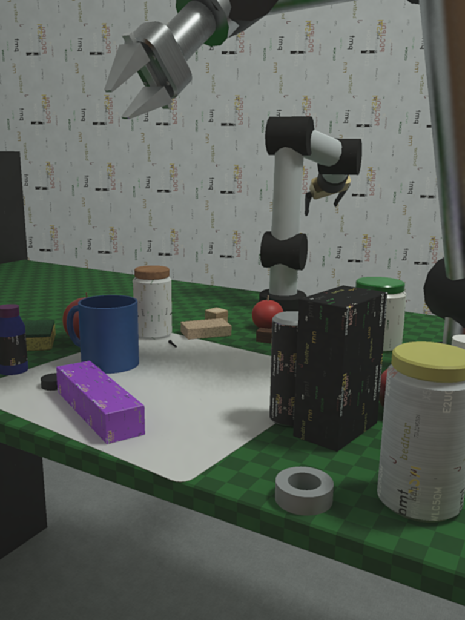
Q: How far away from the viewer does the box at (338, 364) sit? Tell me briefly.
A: About 0.643 meters.
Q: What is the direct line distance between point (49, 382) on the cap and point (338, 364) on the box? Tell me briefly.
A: It comes to 0.41 meters.
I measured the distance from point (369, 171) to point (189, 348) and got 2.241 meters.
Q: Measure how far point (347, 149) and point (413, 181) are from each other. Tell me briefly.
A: 1.901 meters
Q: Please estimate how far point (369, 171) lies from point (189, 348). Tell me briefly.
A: Based on your figure, 2.241 meters.
